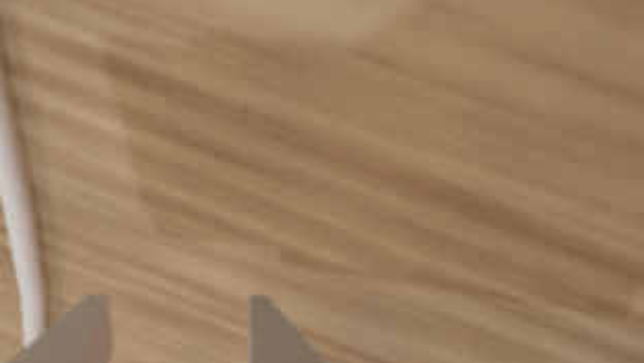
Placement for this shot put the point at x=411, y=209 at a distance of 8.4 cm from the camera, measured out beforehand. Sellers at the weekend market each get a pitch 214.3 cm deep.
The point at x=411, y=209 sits 8.4 cm from the camera.
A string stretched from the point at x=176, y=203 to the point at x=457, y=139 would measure 4 cm.
